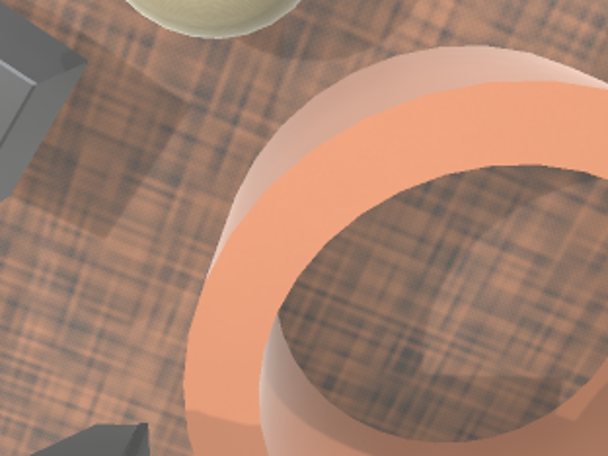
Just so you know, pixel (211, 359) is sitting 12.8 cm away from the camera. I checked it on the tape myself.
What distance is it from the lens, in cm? 12.8 cm
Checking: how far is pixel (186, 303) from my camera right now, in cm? 17.8 cm
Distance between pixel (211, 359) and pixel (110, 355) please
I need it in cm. 6.1 cm
